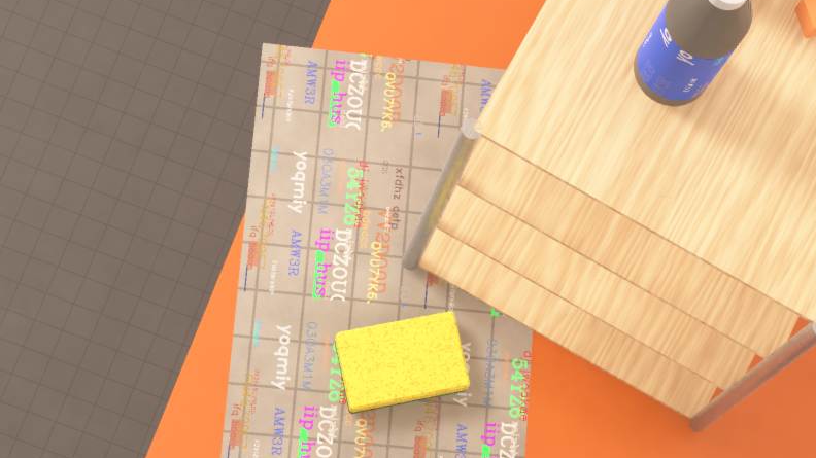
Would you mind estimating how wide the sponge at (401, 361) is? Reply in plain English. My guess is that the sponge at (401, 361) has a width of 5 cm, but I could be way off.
Close to 7 cm.
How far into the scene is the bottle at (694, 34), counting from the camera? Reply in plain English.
162 cm from the camera.
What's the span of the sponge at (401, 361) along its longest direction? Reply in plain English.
11 cm or so.
